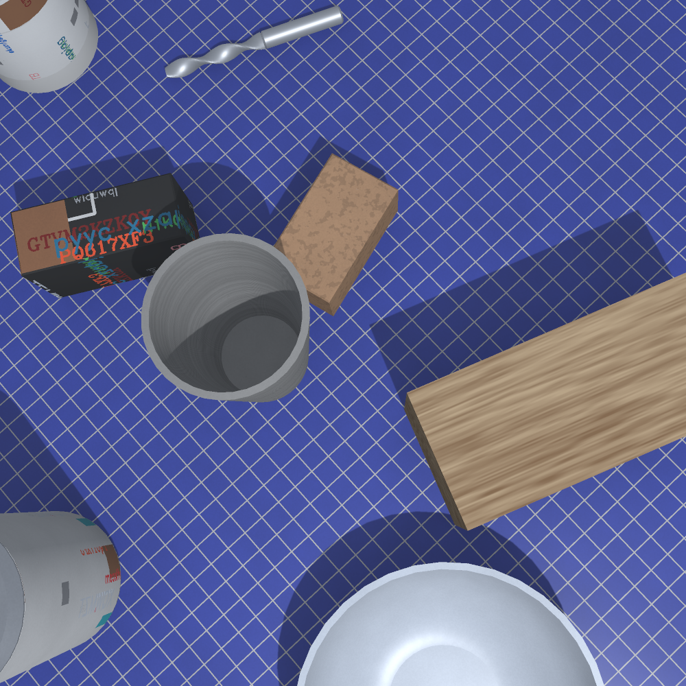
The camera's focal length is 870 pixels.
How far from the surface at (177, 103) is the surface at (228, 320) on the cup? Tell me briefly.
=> Around 12.7 centimeters.
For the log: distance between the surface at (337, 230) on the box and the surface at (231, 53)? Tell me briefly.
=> About 12.5 centimeters apart.
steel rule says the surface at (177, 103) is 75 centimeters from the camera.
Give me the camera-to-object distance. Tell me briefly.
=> That's given as 75 centimeters.
